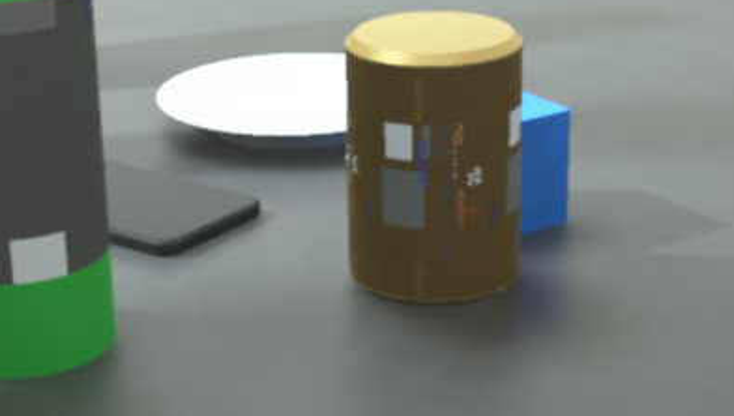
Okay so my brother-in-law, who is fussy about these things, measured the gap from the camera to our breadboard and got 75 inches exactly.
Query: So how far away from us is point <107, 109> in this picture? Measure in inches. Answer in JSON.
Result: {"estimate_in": 41.5}
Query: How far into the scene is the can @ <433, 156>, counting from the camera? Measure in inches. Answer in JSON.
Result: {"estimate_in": 29.8}
